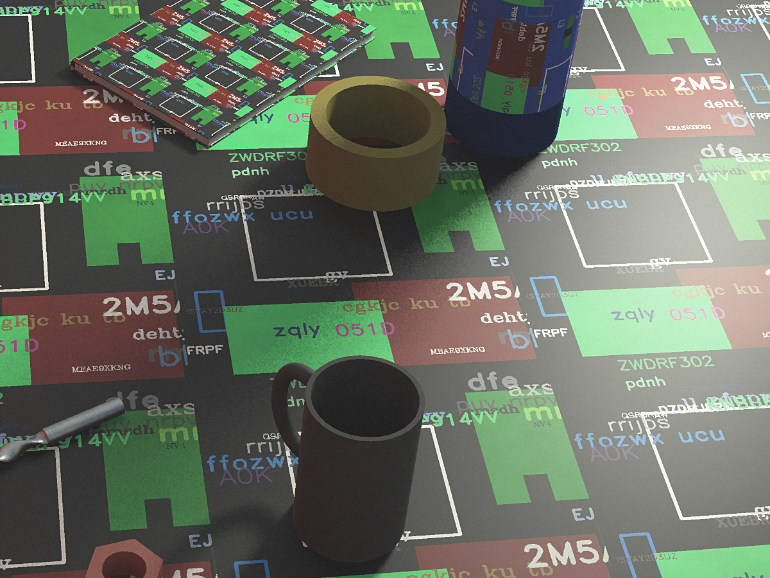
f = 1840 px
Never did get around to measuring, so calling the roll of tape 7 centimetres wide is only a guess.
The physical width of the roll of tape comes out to 10 centimetres.
